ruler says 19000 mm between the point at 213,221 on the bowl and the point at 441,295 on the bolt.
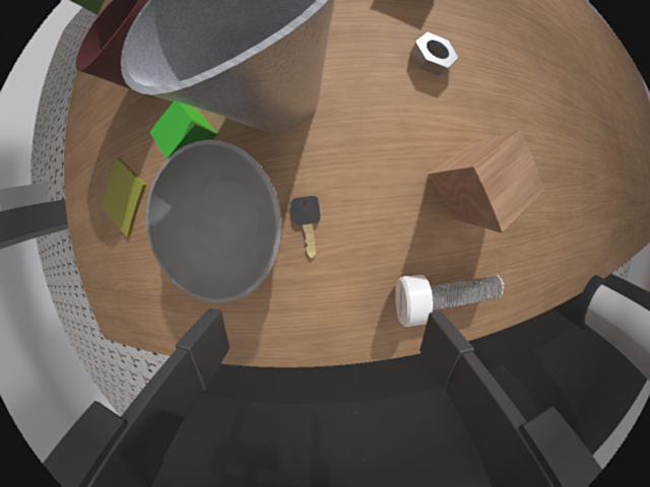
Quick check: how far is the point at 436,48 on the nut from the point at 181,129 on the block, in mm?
roughly 212 mm
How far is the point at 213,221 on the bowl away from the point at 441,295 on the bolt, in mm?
About 185 mm, going by the photo. Is 19000 mm a typo?
